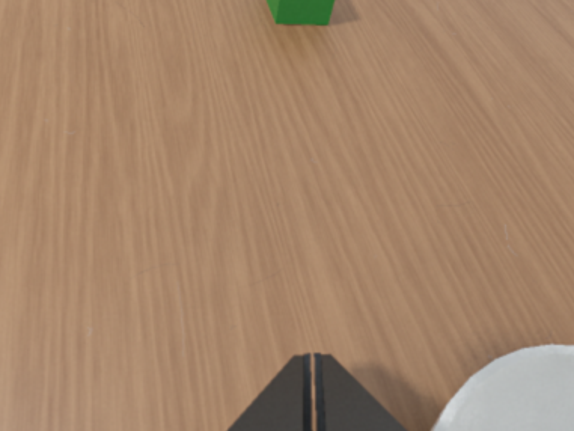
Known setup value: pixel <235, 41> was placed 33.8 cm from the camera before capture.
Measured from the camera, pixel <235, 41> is 33.8 cm away.
